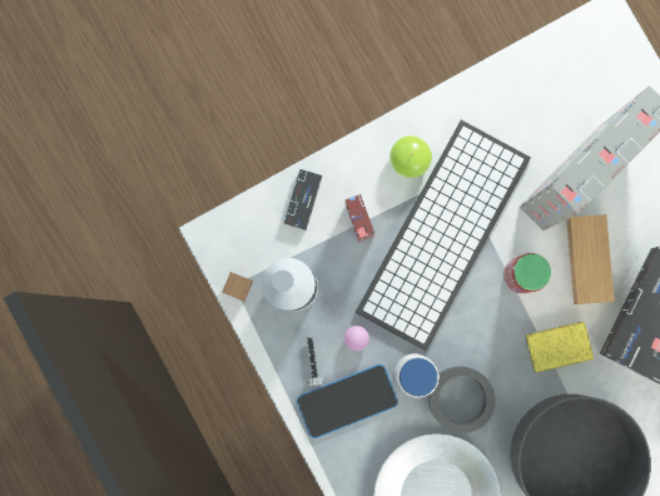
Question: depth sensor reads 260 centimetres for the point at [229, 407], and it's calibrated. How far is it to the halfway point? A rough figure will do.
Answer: It works out to 130 centimetres.

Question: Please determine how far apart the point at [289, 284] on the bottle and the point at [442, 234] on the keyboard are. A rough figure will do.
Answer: I get 39 centimetres.

